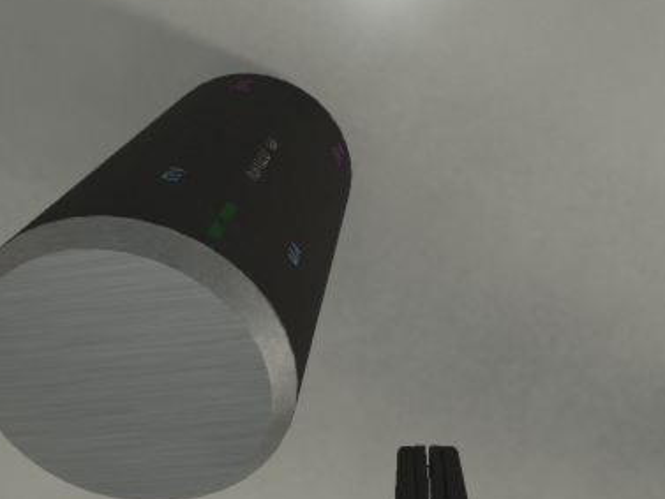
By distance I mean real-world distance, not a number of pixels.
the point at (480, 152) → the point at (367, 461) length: 14.1 centimetres
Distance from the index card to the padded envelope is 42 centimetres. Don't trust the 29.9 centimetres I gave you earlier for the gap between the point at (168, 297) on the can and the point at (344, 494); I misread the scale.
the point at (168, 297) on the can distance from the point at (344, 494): 20.9 centimetres
